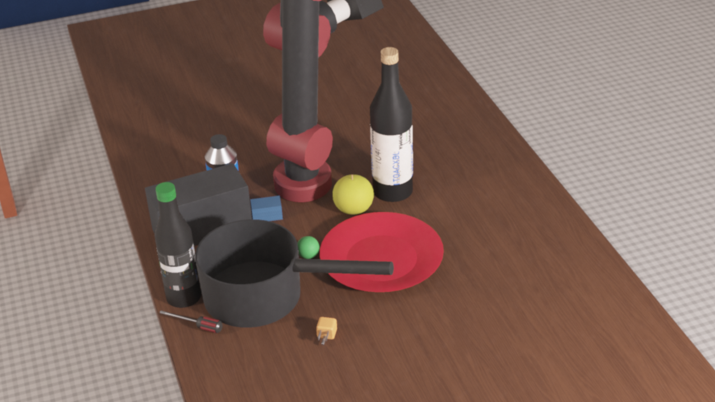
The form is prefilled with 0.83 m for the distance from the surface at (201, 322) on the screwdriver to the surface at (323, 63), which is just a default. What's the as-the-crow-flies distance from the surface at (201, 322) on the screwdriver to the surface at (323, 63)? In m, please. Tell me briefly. About 0.86 m.
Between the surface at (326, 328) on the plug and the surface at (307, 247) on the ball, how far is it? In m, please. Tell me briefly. About 0.2 m, straight-line.
